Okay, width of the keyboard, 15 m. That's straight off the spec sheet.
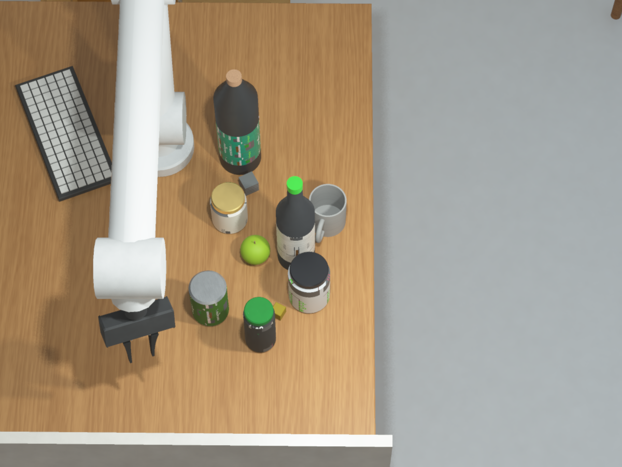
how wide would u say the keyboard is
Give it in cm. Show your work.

15 m can't be right, so I'll go by the picture.
Depth ≈ 337.6 cm
Edge pixels: (37, 144), (95, 122)
Span in the image = √((95 − 37)² + (144 − 122)²) = 62 px
Focal length ≈ 1600 px
Actual span = depth × span in the image ÷ focal length = 337.6 × 62 ÷ 1600 = 13.1 cm
